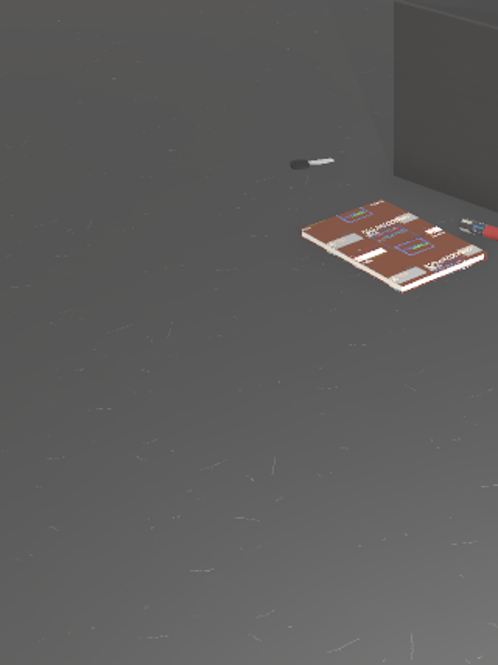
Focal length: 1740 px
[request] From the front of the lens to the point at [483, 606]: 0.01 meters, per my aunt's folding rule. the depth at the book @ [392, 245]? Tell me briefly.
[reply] Around 1.89 meters.
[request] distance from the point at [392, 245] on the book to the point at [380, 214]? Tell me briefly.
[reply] I get 0.08 meters.
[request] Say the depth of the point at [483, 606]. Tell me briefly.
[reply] About 1.37 meters, going by the photo. Is 0.01 meters a typo?
